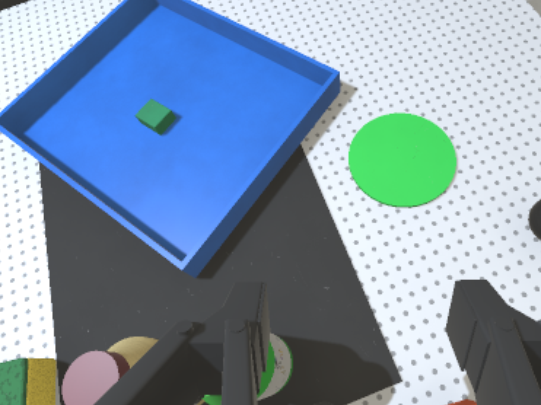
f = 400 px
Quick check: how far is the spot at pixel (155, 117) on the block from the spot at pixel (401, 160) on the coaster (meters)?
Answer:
0.258 m
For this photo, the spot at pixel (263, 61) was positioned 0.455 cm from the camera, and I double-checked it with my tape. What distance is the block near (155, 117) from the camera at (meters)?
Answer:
0.429 m
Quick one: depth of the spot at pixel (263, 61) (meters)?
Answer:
0.455 cm can't be right. It looks like about 0.455 m.
